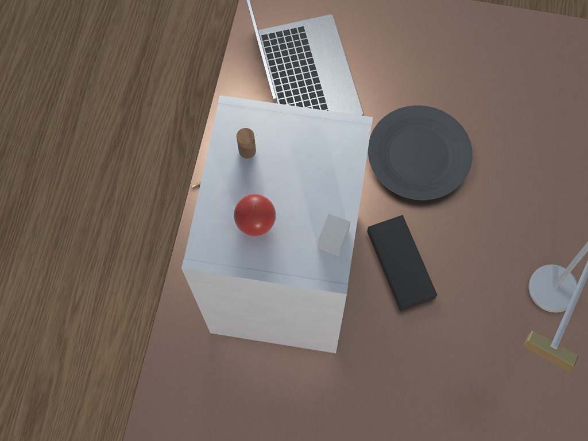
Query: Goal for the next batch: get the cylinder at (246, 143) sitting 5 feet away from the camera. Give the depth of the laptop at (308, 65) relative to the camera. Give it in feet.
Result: 7 feet
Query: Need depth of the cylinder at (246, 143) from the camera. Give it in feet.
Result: 4.8 feet
